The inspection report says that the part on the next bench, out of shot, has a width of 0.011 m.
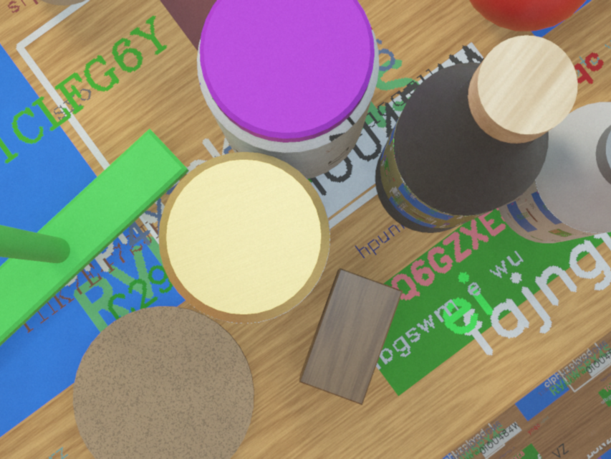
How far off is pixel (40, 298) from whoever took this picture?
0.496 m
